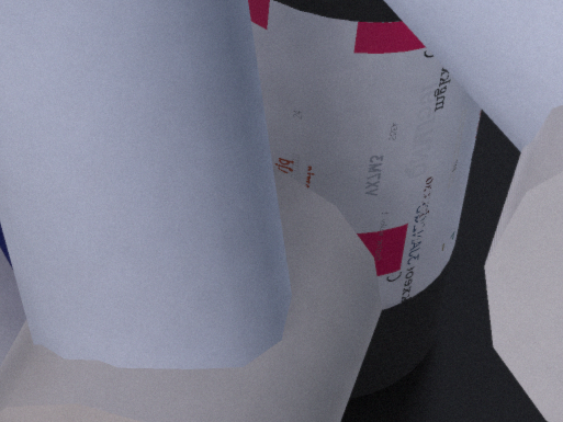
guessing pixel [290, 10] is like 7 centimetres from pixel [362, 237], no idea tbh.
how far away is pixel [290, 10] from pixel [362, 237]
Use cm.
8 centimetres.
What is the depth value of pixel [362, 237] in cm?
57 centimetres.
